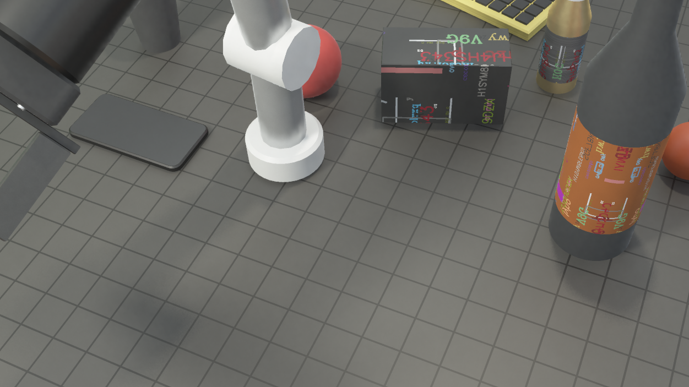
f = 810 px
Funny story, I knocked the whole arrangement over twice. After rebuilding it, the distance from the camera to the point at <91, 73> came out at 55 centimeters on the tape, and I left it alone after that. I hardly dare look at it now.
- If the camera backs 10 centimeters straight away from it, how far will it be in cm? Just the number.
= 65
